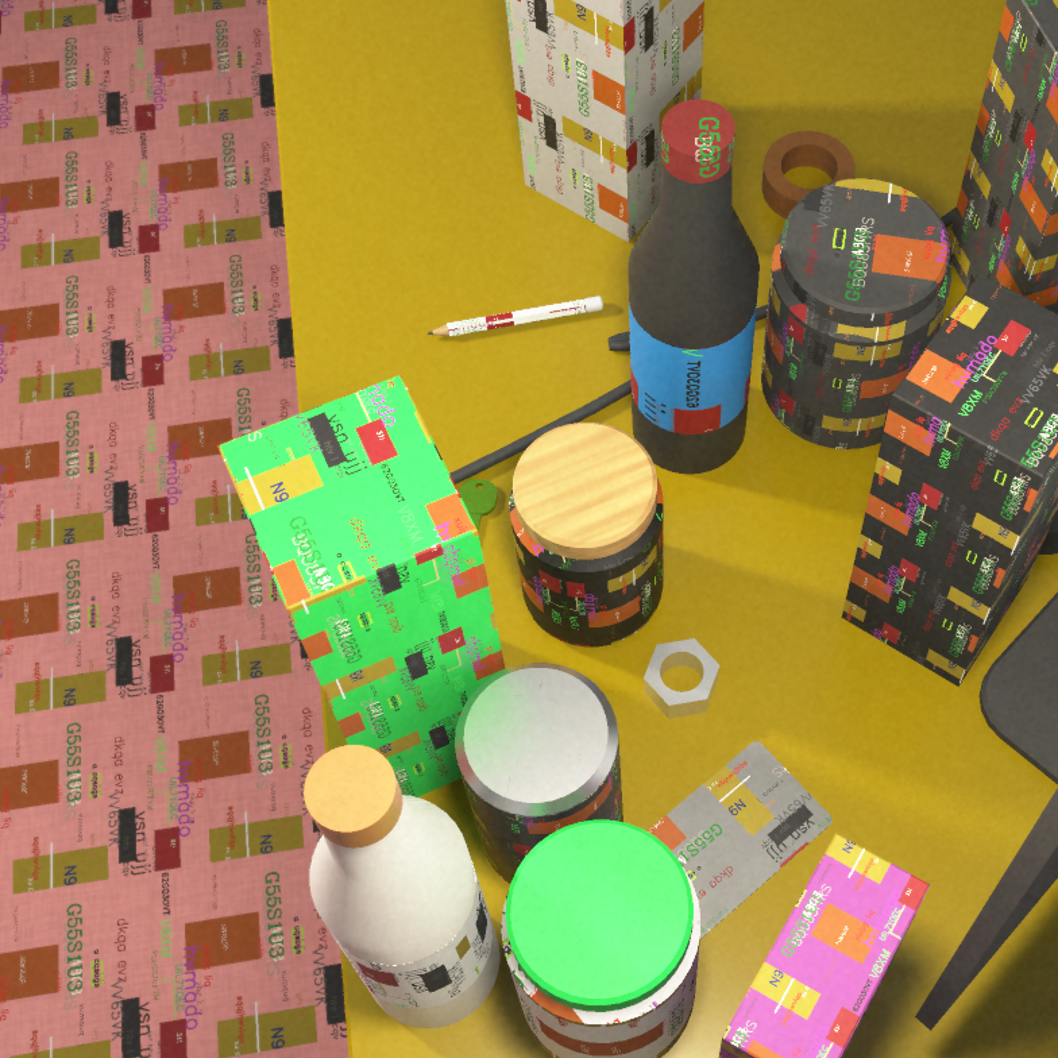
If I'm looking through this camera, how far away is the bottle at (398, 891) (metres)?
0.602 metres
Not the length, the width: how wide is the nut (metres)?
0.036 metres
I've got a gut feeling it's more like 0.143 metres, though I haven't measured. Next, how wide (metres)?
0.036 metres
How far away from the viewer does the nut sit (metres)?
0.819 metres
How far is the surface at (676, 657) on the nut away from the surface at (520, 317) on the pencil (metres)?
0.218 metres
